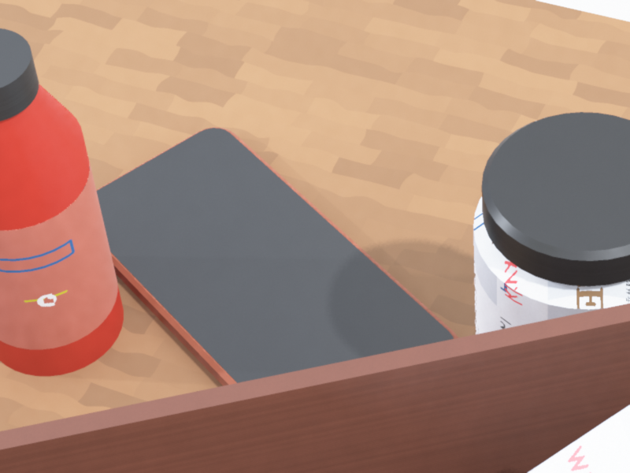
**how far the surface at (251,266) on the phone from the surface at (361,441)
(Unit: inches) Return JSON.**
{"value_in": 6.7}

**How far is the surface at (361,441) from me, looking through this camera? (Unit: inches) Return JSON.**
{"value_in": 20.4}

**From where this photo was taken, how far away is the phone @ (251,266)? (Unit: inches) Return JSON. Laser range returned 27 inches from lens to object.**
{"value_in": 27}

